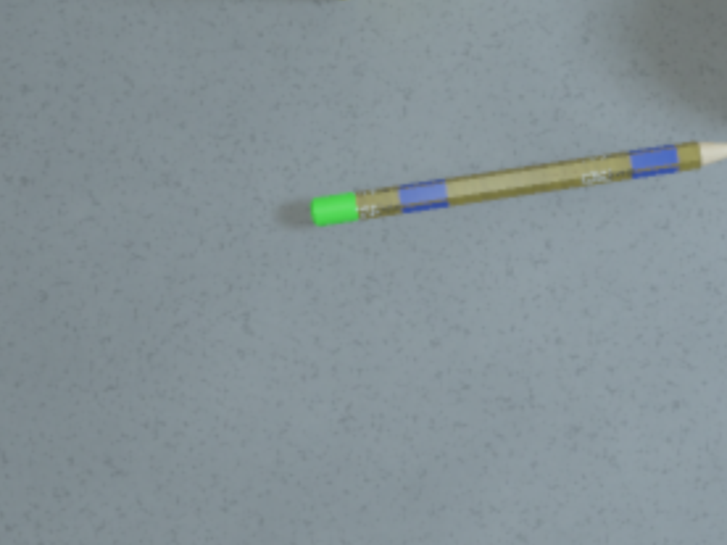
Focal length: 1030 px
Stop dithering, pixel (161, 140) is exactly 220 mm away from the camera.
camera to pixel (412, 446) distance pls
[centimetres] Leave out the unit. 20.7
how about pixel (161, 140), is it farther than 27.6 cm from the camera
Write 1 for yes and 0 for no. 0
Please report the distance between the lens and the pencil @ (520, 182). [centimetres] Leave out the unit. 20.4
